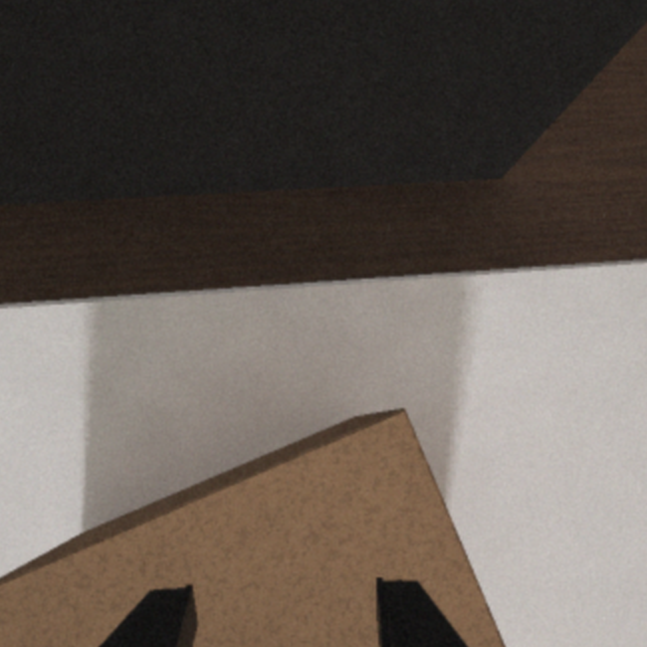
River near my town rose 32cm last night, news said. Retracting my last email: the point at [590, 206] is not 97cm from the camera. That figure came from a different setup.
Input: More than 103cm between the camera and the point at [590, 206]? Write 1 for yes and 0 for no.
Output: 1
